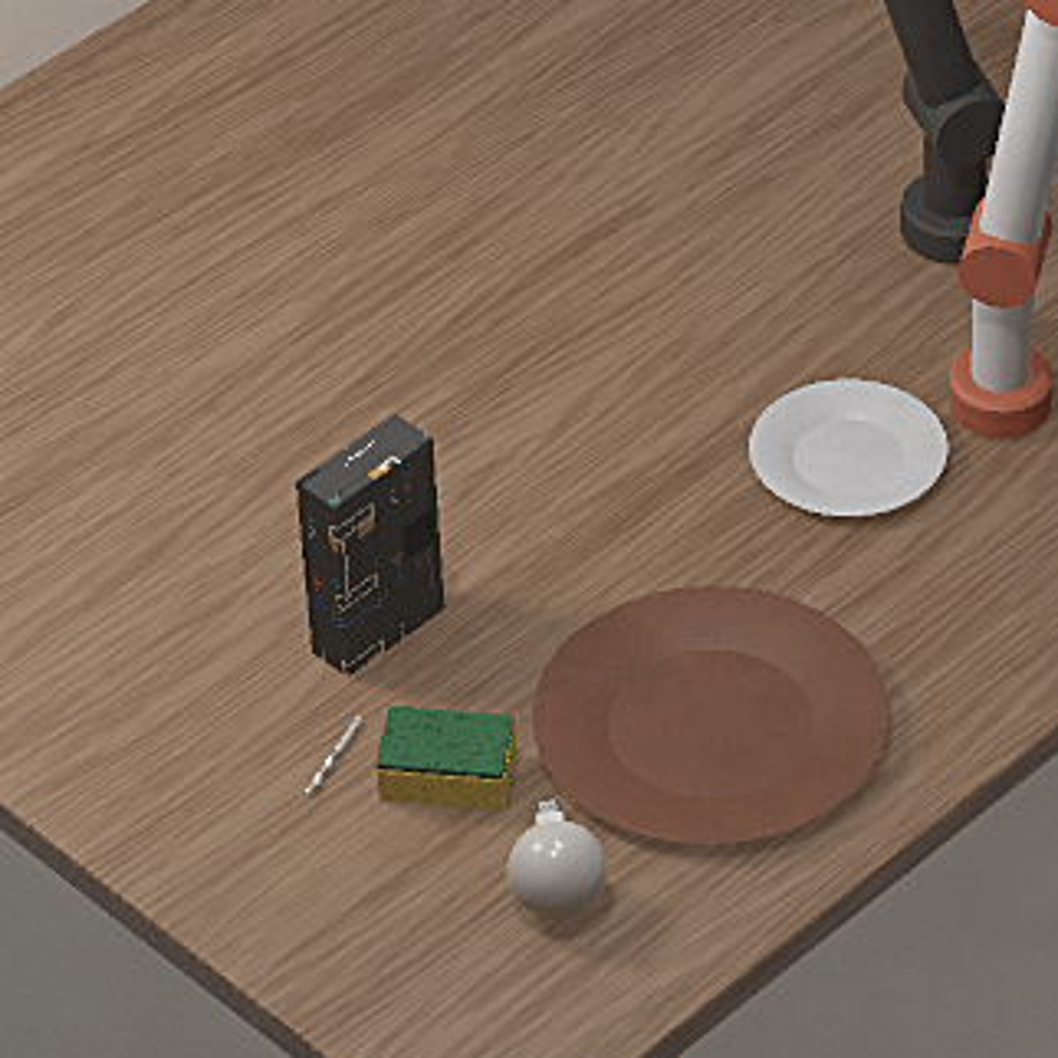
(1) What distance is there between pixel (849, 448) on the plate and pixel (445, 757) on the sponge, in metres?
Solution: around 0.44 m
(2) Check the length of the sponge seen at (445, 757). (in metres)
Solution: around 0.09 m
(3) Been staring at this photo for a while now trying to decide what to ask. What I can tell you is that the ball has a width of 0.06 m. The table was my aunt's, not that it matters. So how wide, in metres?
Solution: 0.06 m
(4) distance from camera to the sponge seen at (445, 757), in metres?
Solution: around 3.36 m
